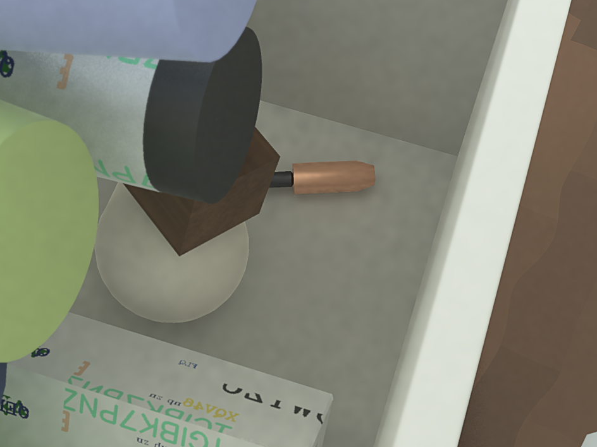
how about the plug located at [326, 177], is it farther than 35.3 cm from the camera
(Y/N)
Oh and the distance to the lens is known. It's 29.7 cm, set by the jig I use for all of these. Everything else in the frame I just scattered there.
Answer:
N
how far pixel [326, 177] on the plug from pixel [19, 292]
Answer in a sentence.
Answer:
Taking depth into account, pixel [326, 177] on the plug and pixel [19, 292] are 13.6 cm apart.
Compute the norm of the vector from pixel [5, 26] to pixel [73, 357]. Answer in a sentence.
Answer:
The 3D distance between pixel [5, 26] and pixel [73, 357] comes to 10.2 cm.
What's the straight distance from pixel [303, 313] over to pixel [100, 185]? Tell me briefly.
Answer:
Straight-line distance, pixel [303, 313] to pixel [100, 185]: 7.1 cm.
